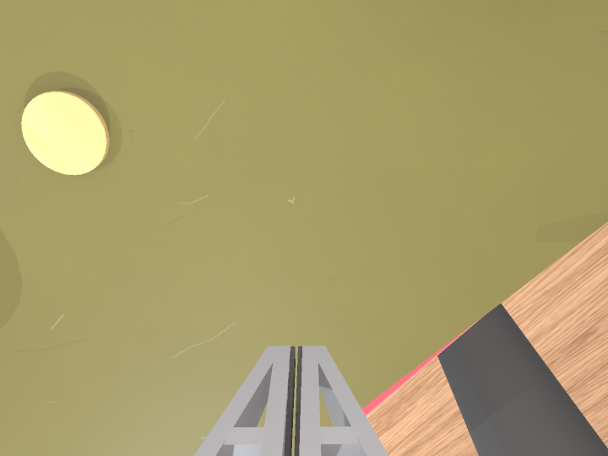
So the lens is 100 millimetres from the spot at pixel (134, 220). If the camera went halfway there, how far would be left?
50 millimetres
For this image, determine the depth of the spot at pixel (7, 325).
112 millimetres
